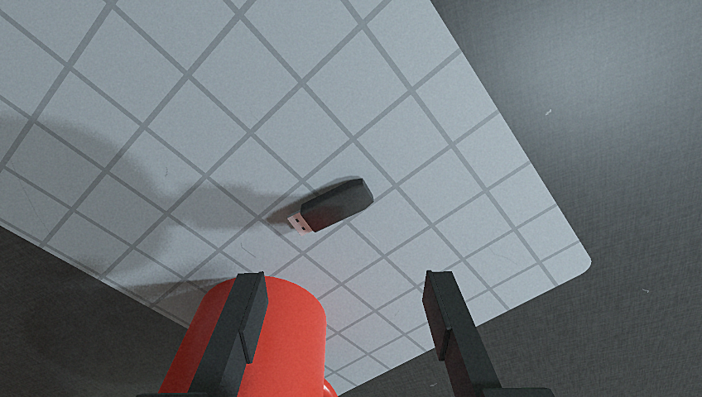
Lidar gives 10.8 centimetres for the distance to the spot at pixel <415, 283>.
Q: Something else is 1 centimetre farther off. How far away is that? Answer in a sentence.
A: That comes to 11.8 centimetres.
